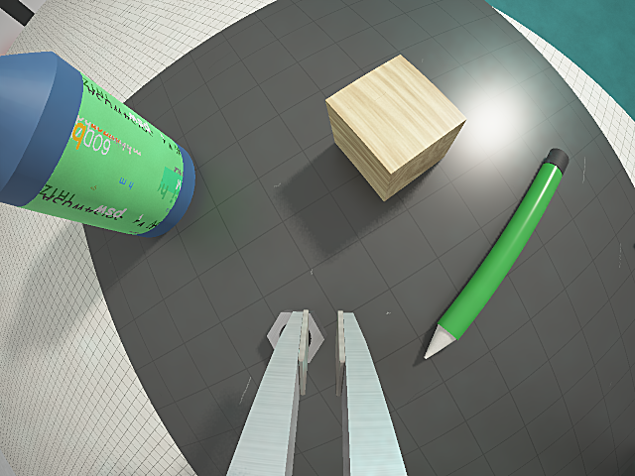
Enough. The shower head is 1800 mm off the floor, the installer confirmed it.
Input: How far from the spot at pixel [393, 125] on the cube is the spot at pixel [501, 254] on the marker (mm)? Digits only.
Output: 85
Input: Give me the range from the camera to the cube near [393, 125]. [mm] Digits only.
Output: 122
